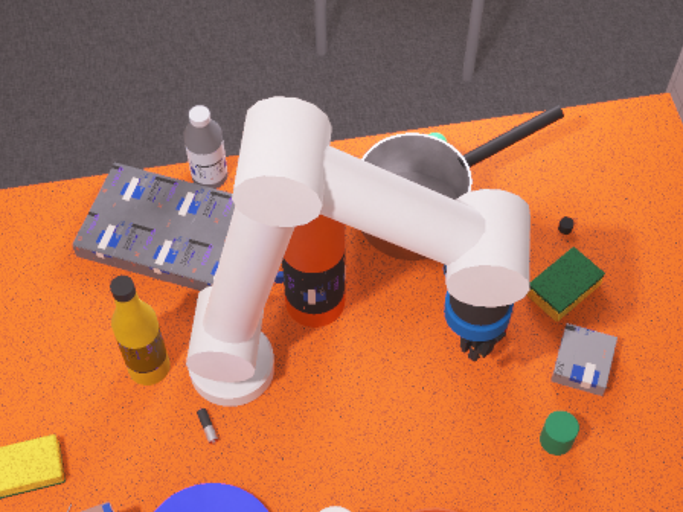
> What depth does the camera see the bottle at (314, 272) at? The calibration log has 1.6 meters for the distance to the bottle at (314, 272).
1.6 meters
